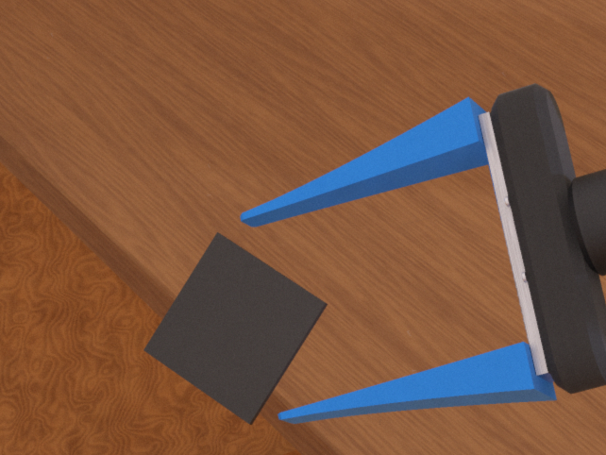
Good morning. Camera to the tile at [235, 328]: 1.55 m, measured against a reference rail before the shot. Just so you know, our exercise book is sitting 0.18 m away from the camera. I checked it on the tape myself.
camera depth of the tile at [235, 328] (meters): 1.55
